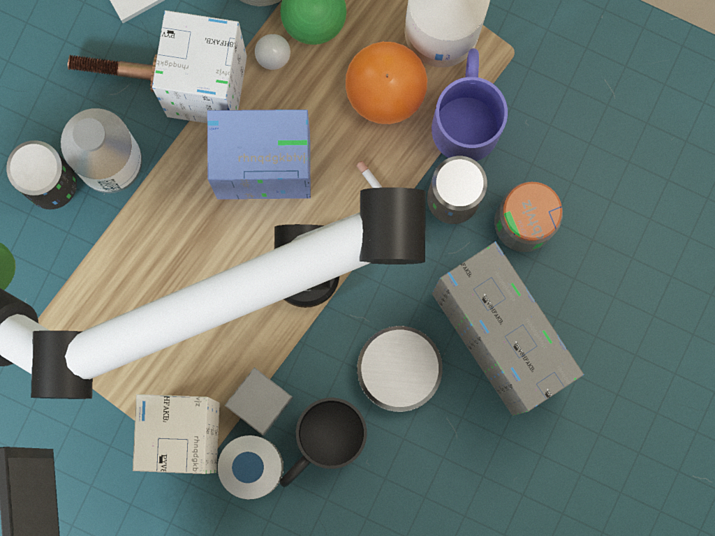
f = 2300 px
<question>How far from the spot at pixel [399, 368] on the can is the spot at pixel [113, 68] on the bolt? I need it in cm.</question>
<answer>Estimated: 42 cm.</answer>
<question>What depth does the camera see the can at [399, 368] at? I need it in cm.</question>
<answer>Roughly 229 cm from the viewpoint.</answer>
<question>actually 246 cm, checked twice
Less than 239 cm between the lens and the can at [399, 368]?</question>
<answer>no</answer>
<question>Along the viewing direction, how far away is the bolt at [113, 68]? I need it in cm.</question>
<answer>The camera is 250 cm from the bolt at [113, 68].</answer>
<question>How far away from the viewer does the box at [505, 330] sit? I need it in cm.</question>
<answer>228 cm.</answer>
